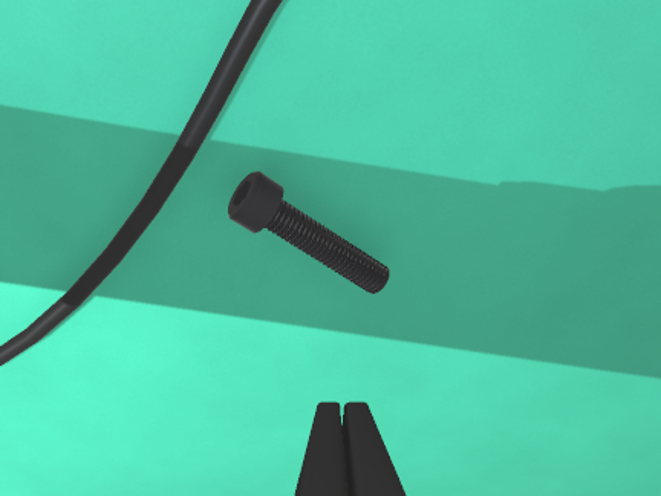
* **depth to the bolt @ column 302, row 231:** 0.188m.
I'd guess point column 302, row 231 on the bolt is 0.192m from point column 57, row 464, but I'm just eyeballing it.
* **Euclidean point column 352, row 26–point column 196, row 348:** 0.126m.
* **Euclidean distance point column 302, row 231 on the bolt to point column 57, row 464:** 0.176m.
